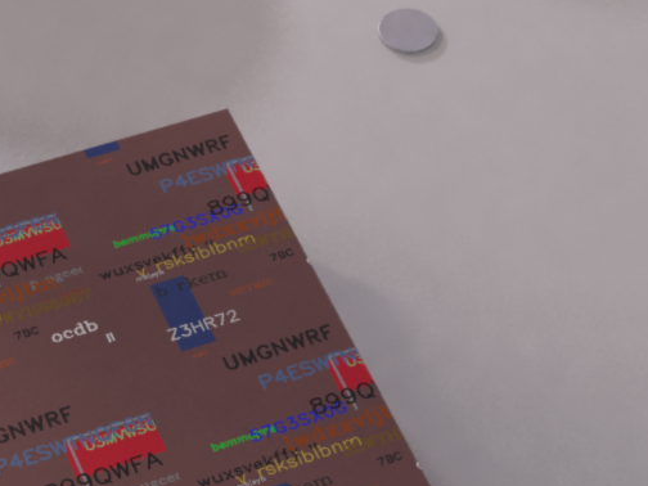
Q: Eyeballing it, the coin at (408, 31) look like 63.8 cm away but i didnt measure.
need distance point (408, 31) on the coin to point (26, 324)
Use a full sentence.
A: The Euclidean distance from point (408, 31) on the coin to point (26, 324) measures 20.7 cm.
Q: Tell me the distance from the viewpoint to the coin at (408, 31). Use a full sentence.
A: The camera sees the coin at (408, 31) at a depth of 93.1 cm.
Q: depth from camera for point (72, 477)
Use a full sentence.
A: The distance from the camera to point (72, 477) is 75 cm.
